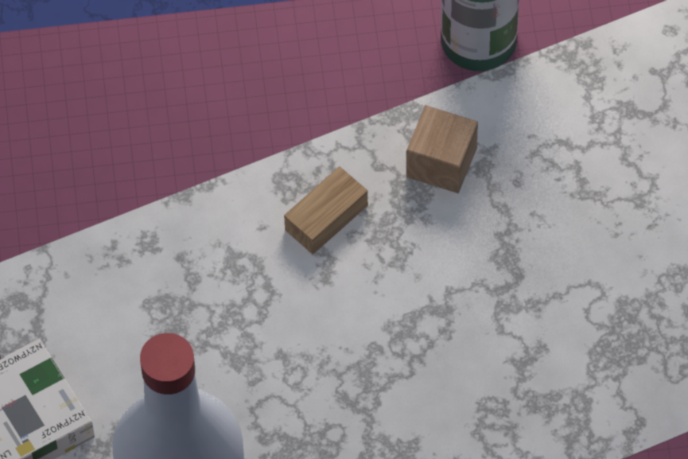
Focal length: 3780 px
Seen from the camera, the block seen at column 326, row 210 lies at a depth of 2.5 meters.
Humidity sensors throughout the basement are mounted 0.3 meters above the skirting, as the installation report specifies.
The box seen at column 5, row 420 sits 2.4 meters from the camera.
